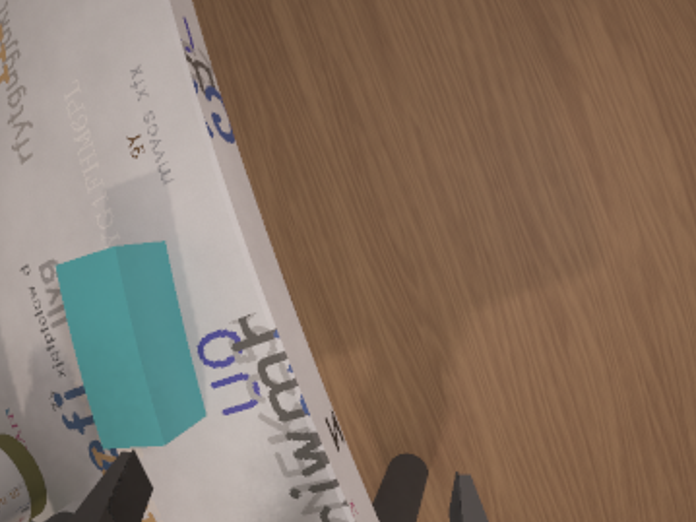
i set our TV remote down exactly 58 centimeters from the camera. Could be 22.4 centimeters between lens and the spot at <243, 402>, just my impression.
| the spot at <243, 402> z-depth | 22.6 centimeters |
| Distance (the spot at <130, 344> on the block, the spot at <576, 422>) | 101.9 centimeters |
